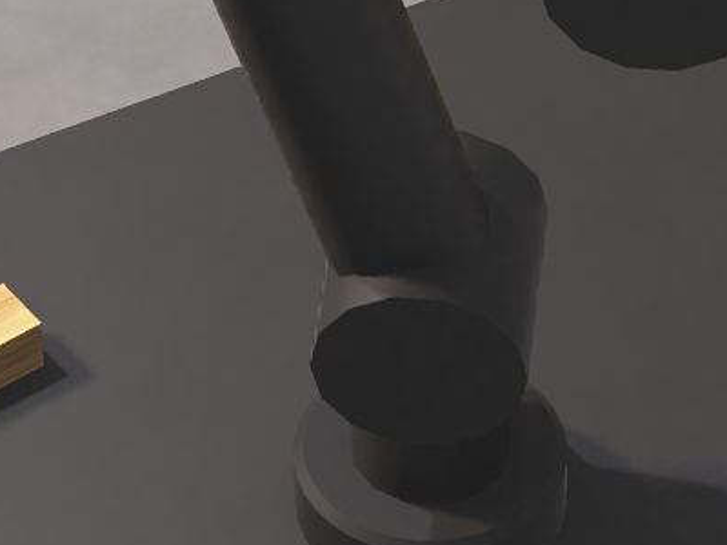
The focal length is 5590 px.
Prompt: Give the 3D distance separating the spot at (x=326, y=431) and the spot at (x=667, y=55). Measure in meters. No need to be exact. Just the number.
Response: 0.3

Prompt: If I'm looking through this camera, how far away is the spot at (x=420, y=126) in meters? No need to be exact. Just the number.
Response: 2

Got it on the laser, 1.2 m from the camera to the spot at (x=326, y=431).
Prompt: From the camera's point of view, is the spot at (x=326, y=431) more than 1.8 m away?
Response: No.

